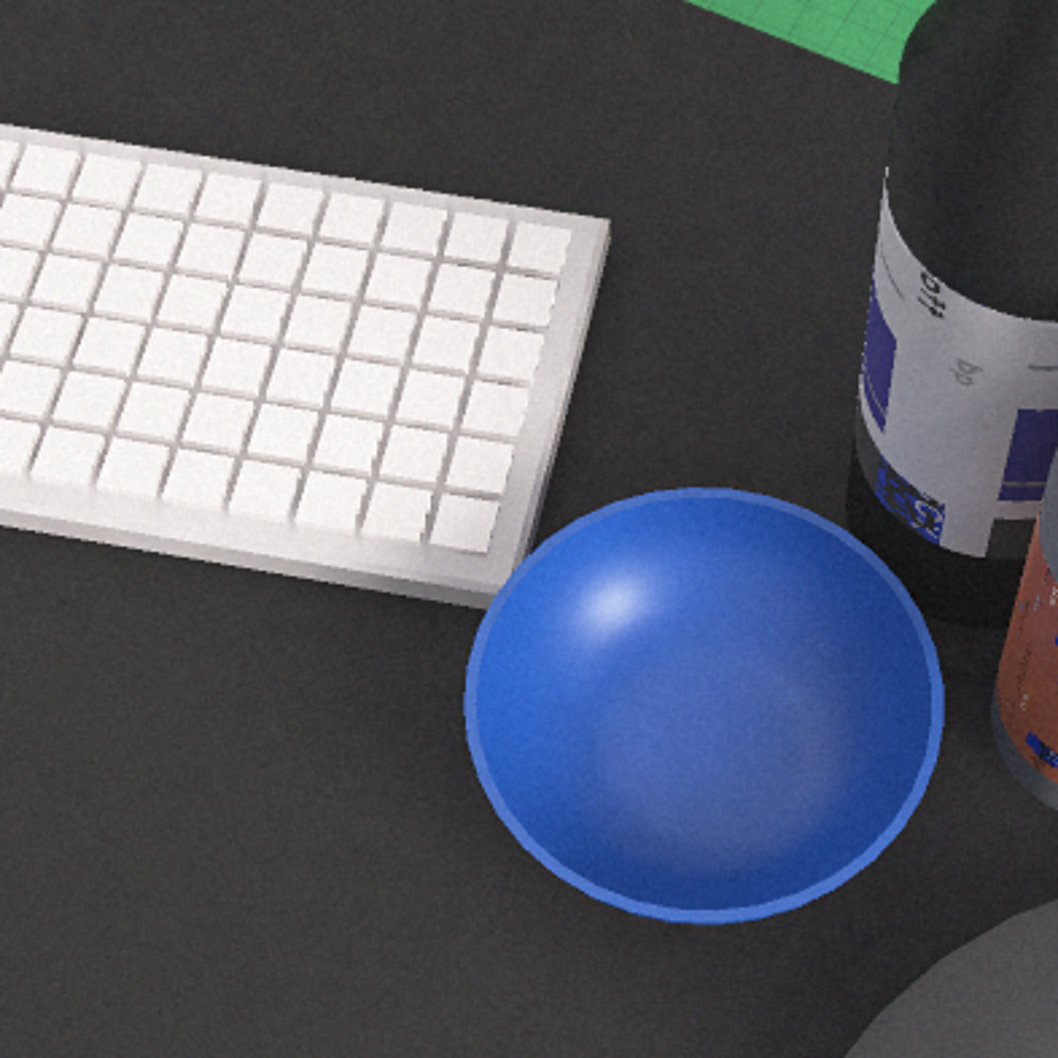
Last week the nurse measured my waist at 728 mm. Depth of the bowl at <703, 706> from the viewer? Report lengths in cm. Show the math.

Physical span: about 12.0 cm
Edge pixels: (513, 832), (894, 578)
Span in the image = sqrt((894 - 513)^2 + (832 - 578)^2) = 458 px
Focal length: about 2500 px
Depth = focal length * physical span / span in the image = 2500 * 12.0 / 458 = 65.5 cm
